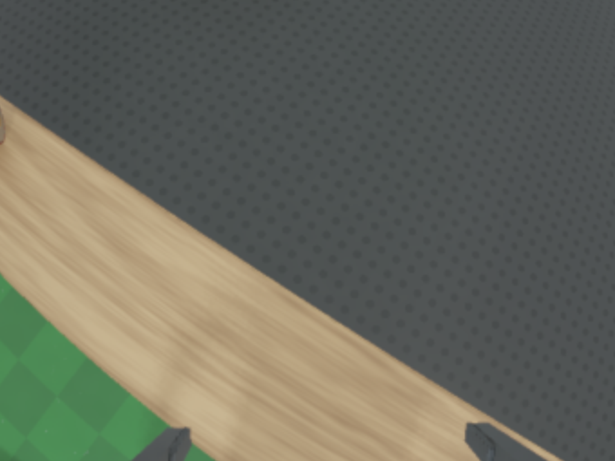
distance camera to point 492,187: 103 cm
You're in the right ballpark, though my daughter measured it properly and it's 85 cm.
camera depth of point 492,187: 85 cm
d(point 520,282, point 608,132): 44 cm
